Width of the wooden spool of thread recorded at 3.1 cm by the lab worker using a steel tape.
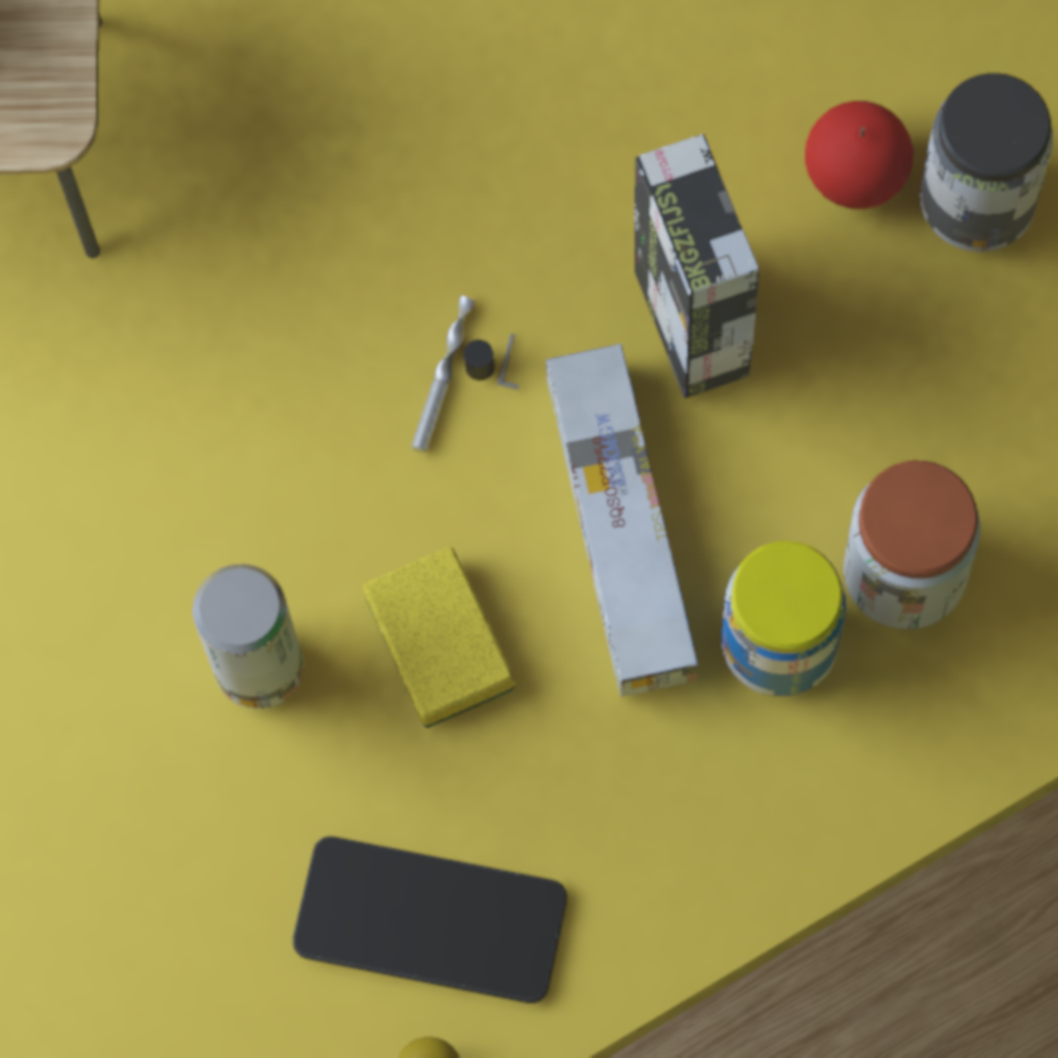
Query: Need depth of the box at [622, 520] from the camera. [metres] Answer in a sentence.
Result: The z-distance from the camera to the box at [622, 520] is 2.31 m.
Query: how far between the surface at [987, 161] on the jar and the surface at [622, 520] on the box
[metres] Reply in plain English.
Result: Straight-line distance, the surface at [987, 161] on the jar to the surface at [622, 520] on the box: 0.3 m.
